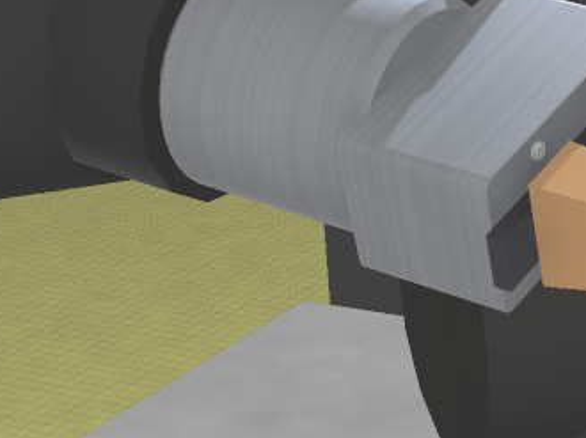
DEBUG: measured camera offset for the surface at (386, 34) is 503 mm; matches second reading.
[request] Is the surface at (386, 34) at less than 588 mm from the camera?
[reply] yep
